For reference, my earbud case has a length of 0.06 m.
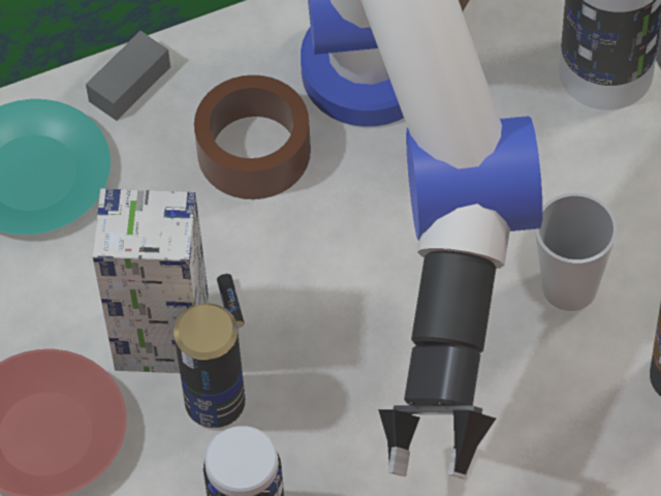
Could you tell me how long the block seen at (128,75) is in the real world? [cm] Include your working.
Distance ≈ 252.8 cm
Edge pixels: (97, 106), (160, 43)
Size in the image = √((160 - 97)² + (106 - 43)²) = 89 px
Focal length ≈ 2730 px
Real size = distance × size in the image / focal length = 252.8 × 89 / 2730 = 8.2 cm
